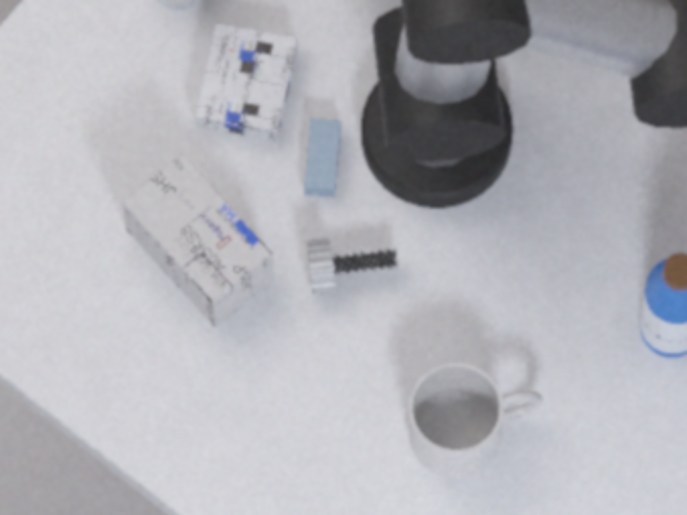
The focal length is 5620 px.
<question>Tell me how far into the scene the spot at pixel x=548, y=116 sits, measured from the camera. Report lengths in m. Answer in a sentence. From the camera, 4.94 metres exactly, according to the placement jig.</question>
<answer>Measured from the camera, the spot at pixel x=548, y=116 is 4.94 metres away.</answer>
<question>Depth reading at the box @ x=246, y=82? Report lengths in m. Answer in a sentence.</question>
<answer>Measured from the camera, the box @ x=246, y=82 is 4.92 metres away.</answer>
